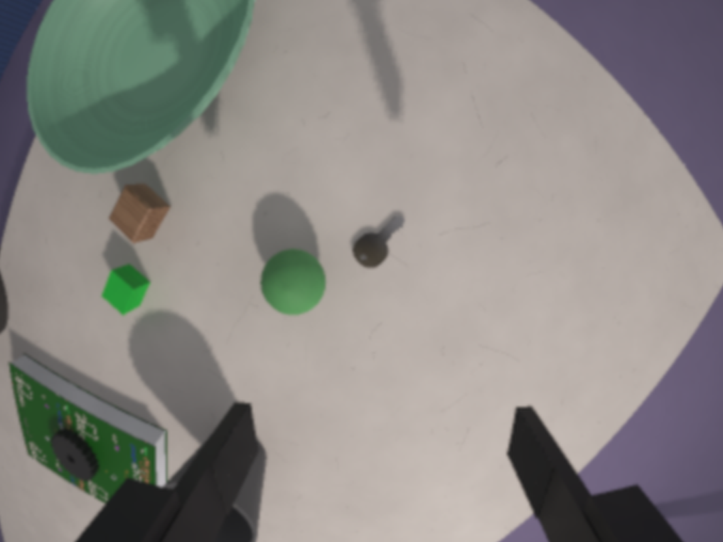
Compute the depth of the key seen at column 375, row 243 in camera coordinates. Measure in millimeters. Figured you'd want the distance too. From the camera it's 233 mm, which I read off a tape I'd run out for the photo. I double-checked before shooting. 233
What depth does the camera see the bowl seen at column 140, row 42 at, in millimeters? 207
